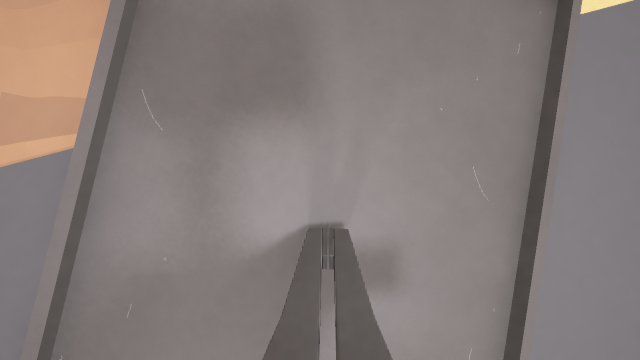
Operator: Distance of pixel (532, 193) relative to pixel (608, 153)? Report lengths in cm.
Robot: 5.4 cm
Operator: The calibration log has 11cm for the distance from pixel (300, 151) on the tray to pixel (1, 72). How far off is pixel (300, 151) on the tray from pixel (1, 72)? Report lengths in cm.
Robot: 11 cm
